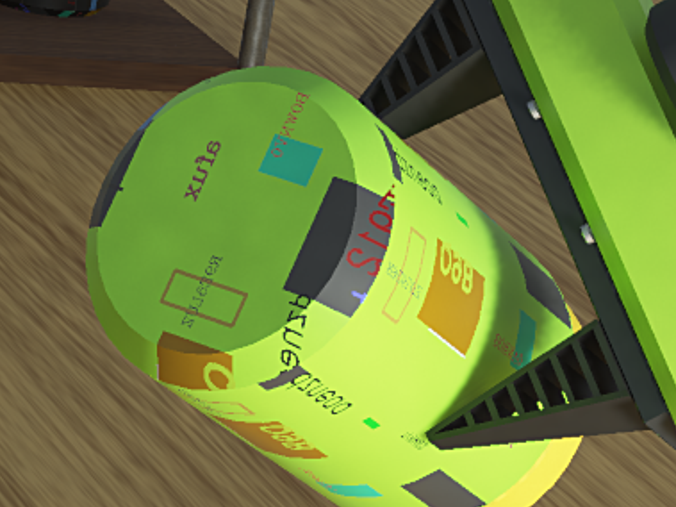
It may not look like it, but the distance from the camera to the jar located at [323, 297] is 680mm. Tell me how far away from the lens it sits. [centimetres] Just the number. 68
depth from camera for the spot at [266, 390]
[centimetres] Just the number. 68.8
